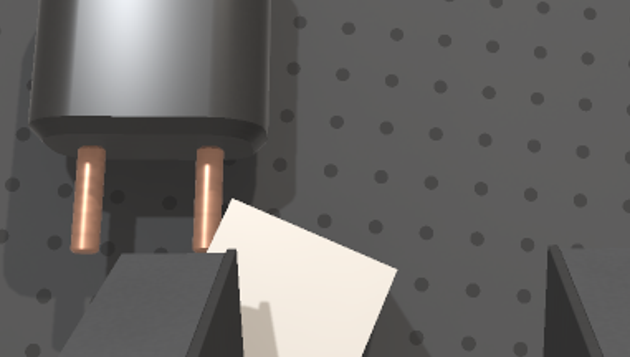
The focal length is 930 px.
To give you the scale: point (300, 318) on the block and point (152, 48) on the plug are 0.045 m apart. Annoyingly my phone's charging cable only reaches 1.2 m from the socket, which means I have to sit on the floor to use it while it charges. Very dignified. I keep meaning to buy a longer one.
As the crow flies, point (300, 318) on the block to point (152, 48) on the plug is 0.045 m.
